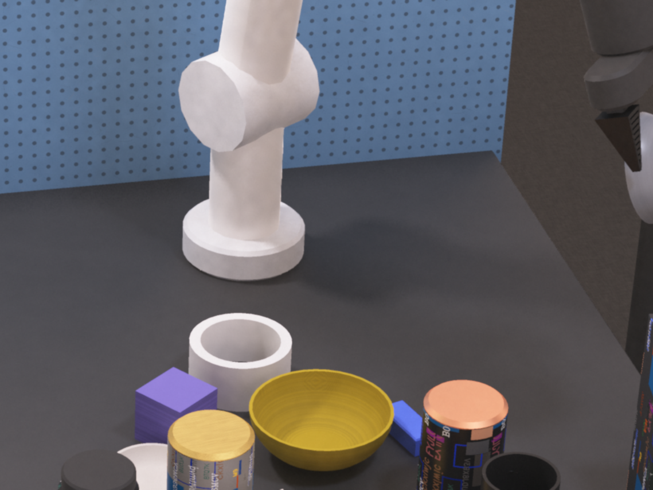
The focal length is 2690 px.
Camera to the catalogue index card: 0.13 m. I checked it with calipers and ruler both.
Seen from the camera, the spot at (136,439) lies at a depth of 2.46 m.
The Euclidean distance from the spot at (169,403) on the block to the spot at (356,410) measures 0.18 m.
